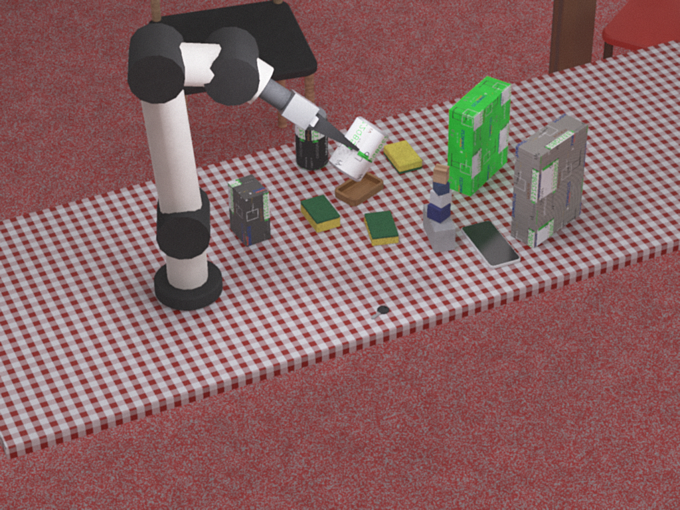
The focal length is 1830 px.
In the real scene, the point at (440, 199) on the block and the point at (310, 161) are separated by 39 centimeters, point to point.
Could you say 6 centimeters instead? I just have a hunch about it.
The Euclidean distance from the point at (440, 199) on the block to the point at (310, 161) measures 39 centimeters.
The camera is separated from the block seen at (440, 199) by 383 centimeters.
